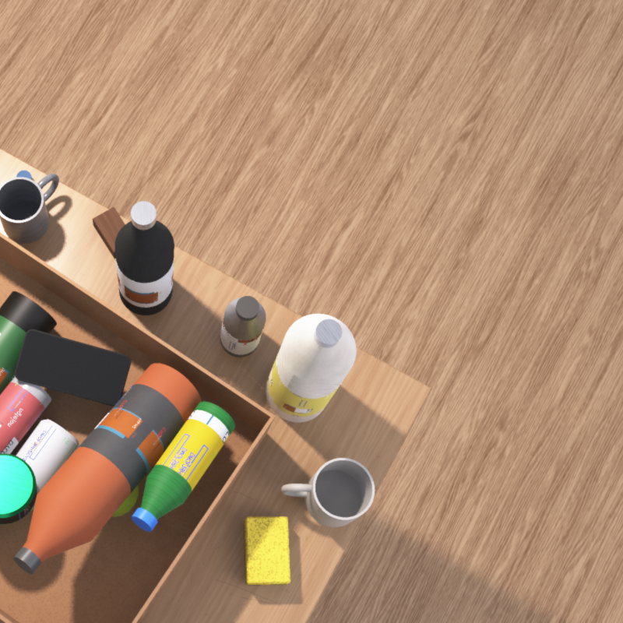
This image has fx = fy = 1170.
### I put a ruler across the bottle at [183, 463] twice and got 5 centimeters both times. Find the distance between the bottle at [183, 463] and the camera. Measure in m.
roughly 1.31 m

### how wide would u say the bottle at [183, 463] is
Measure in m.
0.05 m

